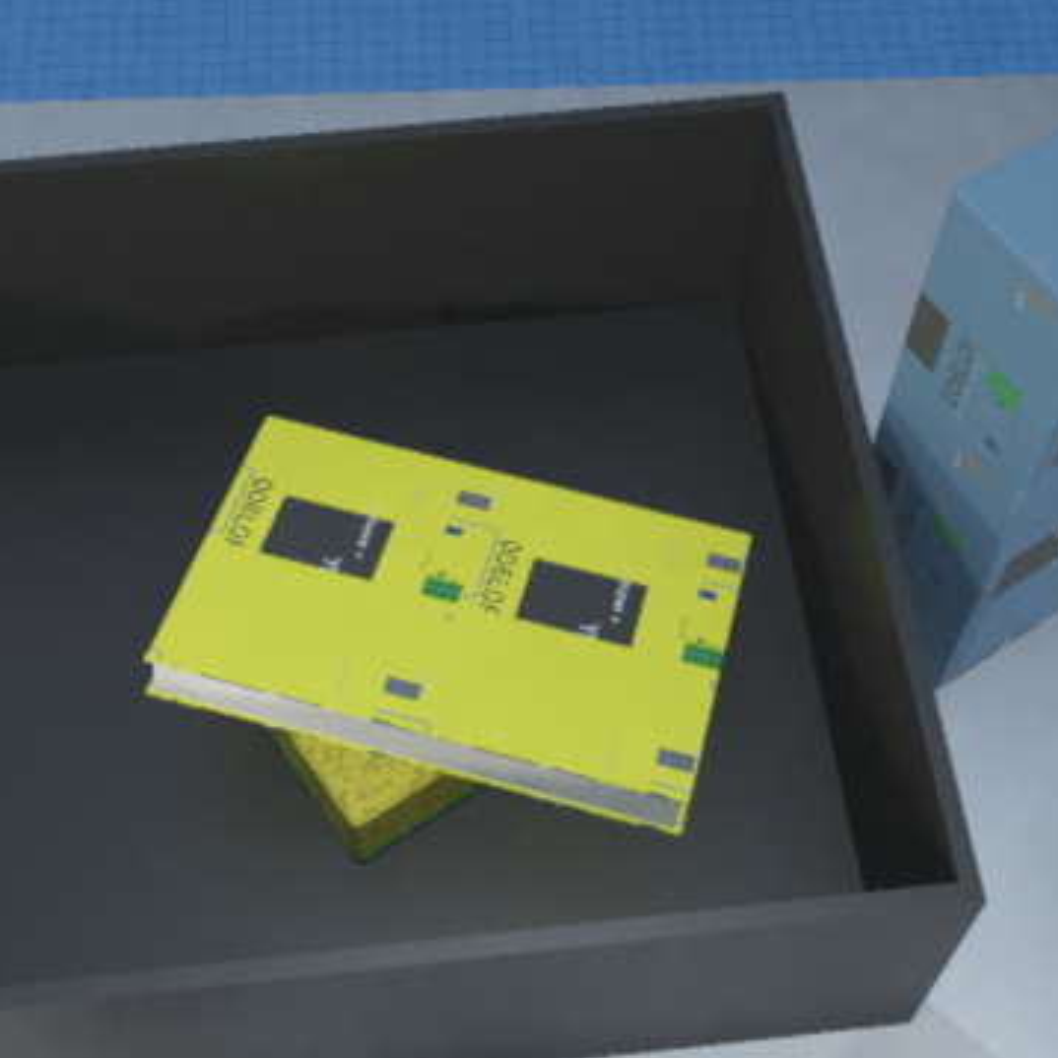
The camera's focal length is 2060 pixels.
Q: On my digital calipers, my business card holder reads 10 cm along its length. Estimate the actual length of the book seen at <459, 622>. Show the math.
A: Depth ~ 68.0 cm
Edges: (202, 549), (713, 685)
Span in the image = sqrt((713 - 202)**2 + (685 - 549)**2) = 529 px
Physical span = depth * span in the image / focal length = 68.0 * 529 / 2060 = 17.5 cm
